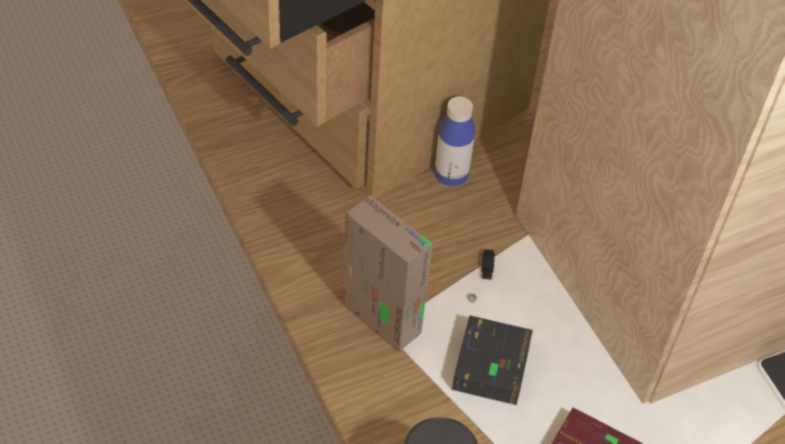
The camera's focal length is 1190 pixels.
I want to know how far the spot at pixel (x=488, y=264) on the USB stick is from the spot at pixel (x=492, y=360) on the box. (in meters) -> 0.15 meters.
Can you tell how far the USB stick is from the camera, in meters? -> 1.41 meters.
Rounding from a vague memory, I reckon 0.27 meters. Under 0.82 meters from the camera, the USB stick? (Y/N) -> N.
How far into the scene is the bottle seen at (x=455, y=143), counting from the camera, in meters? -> 1.44 meters.
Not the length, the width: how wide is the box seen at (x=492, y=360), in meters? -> 0.07 meters.
